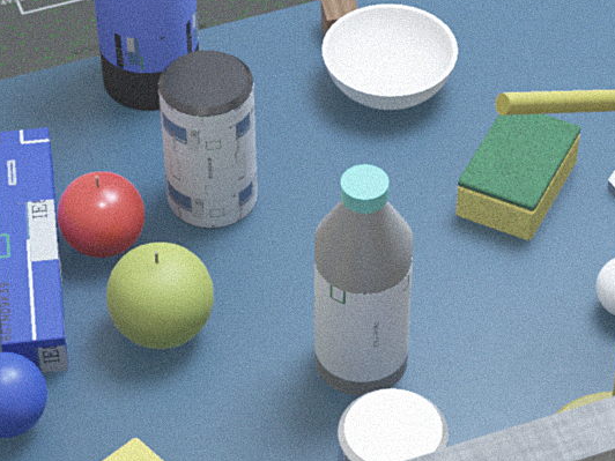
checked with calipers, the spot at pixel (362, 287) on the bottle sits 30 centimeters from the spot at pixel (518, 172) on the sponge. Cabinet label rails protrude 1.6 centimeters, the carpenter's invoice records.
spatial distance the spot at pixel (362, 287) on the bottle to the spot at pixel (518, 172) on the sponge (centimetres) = 30
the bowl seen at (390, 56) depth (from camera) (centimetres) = 225
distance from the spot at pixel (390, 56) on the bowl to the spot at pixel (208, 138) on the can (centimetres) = 33
